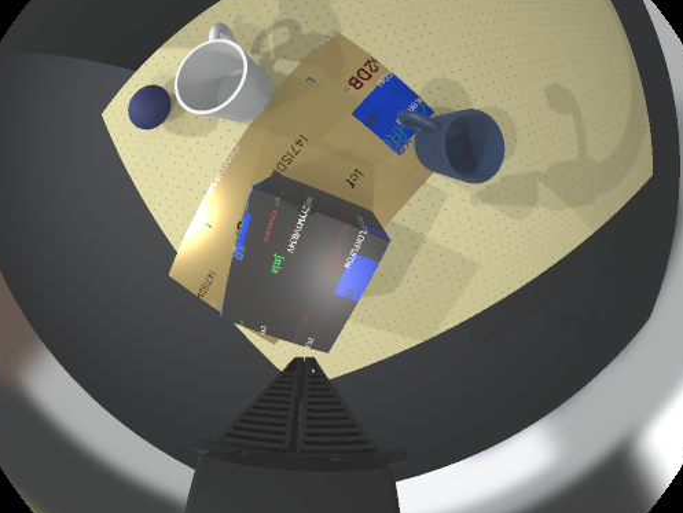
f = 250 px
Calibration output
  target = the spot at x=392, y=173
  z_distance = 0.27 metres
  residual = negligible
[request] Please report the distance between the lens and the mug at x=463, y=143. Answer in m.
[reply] 0.252 metres.
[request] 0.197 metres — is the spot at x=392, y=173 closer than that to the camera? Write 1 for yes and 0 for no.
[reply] 0
